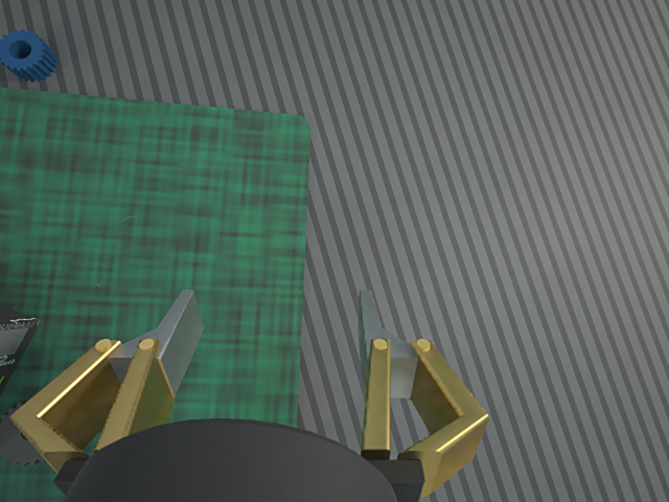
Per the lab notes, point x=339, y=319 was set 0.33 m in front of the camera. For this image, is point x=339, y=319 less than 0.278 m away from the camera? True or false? False
